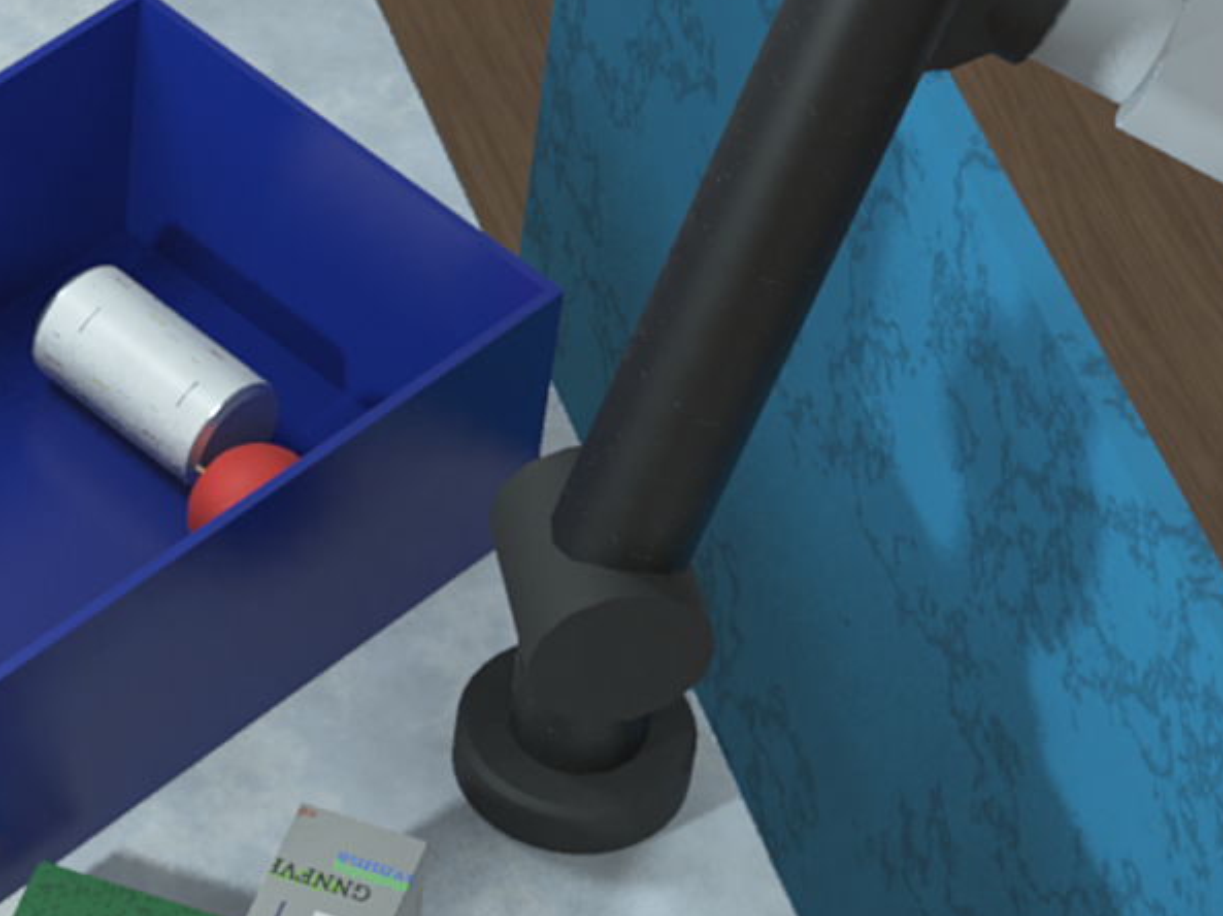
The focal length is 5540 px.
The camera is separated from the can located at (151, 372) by 283 cm.
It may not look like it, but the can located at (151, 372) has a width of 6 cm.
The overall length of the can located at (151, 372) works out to 12 cm.
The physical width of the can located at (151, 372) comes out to 6 cm.
